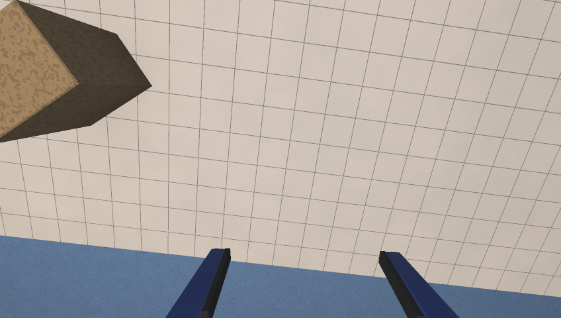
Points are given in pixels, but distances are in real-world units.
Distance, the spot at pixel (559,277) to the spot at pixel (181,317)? 37.4 centimetres
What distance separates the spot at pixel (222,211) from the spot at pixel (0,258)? 193.3 centimetres
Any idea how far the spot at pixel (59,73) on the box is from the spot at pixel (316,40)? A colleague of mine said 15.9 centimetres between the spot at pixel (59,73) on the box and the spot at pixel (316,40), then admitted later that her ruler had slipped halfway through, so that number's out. 16.5 centimetres
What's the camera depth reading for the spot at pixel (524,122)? 21.1 centimetres
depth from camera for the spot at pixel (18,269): 137.3 centimetres
